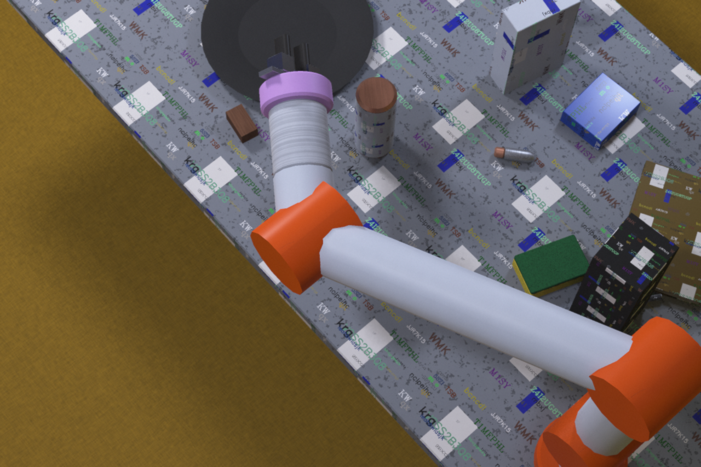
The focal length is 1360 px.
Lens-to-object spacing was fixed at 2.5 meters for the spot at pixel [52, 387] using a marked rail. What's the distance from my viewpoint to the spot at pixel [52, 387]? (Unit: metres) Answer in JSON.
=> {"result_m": 2.5}
